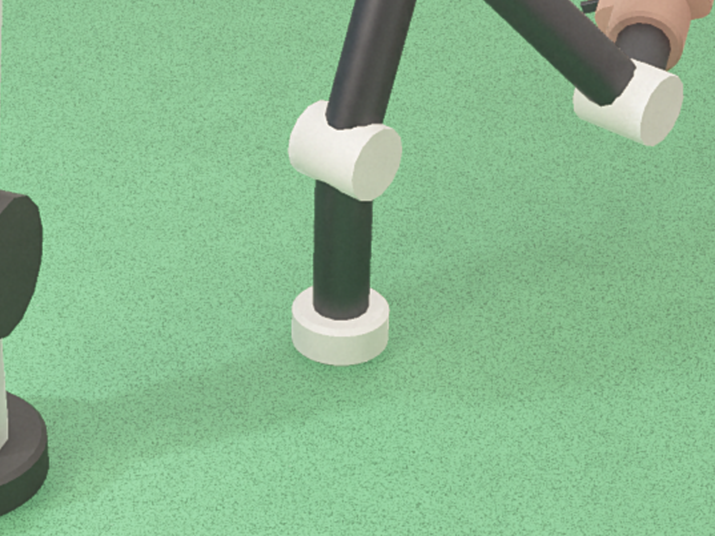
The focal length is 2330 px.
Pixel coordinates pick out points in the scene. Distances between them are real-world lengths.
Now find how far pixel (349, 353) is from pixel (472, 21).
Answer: ~2 ft.
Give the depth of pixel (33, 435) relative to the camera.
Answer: ~5.5 ft.
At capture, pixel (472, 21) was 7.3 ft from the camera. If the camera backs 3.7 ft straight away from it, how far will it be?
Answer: 11 ft.
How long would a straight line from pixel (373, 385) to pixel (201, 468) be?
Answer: ~0.5 ft.
